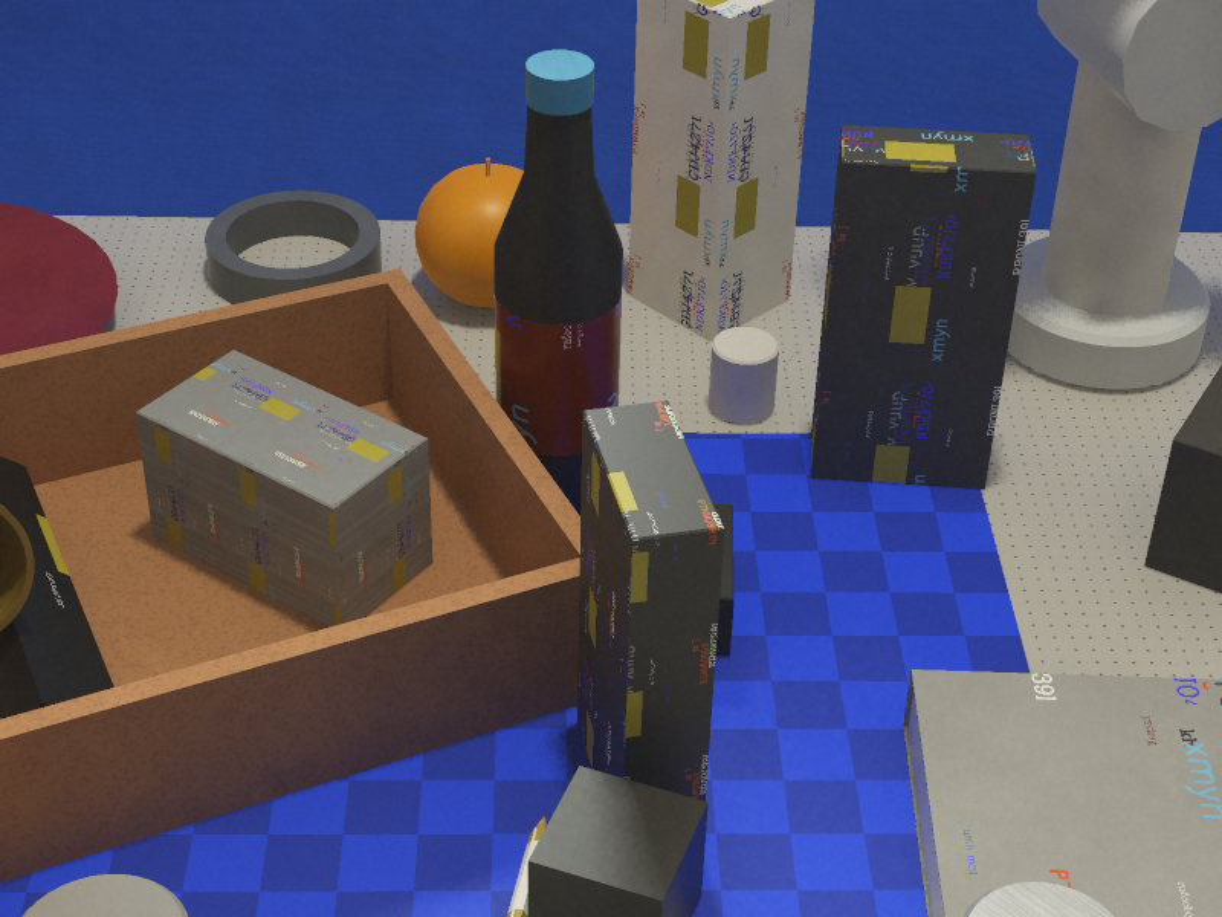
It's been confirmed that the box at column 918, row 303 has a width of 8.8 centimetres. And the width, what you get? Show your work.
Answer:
Physical size = 8.8 cm (from the question)
So the width is 8.8 cm.
